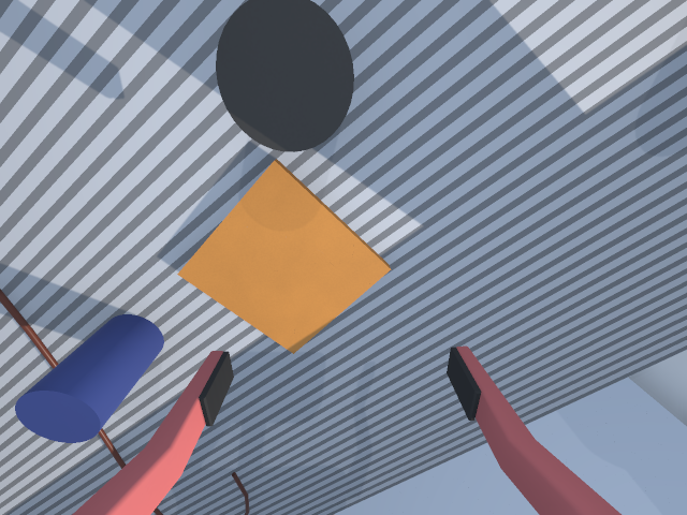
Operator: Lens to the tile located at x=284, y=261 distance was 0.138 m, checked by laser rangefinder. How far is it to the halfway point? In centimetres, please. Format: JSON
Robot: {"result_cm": 6.9}
